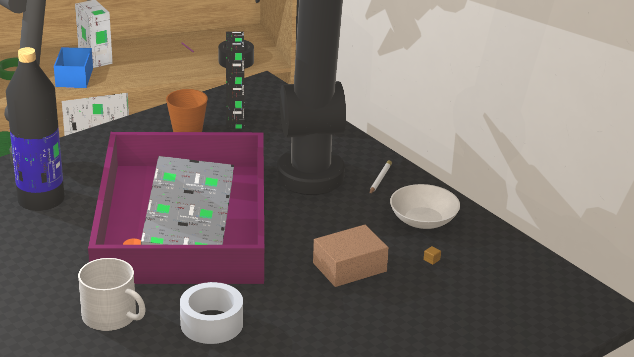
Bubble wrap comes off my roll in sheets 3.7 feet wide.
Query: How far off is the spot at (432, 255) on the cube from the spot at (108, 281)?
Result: 1.9 feet
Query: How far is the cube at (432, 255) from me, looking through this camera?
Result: 7.6 feet
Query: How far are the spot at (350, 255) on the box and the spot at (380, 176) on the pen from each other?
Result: 1.1 feet
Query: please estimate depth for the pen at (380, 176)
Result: 8.4 feet
